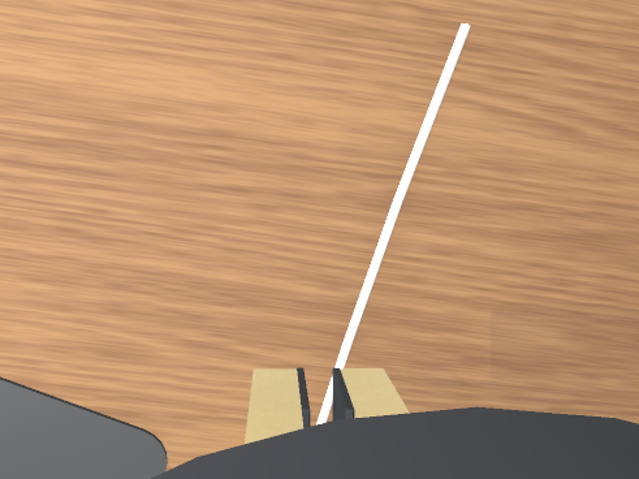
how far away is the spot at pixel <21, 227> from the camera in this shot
Roughly 195 mm
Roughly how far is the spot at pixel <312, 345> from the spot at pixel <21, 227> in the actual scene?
Roughly 117 mm
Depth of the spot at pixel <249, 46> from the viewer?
Roughly 195 mm
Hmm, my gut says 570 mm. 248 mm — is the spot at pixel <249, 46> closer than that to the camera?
Yes
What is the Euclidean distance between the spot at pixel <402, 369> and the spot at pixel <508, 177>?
Roughly 84 mm
